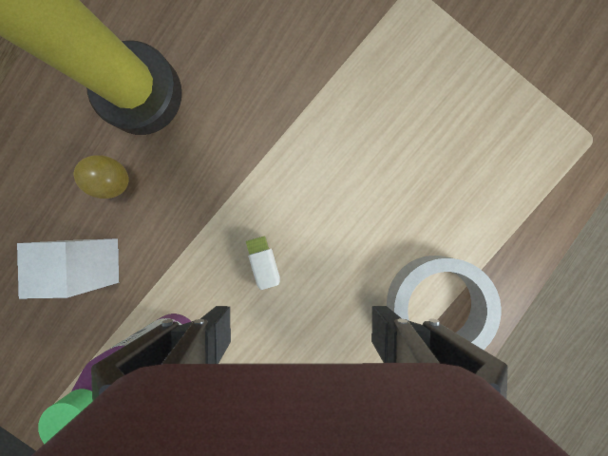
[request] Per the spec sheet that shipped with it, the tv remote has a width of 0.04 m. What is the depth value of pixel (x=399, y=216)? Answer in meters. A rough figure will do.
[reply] 0.27 m
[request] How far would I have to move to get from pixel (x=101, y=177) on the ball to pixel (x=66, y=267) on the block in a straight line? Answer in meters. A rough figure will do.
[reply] 0.09 m
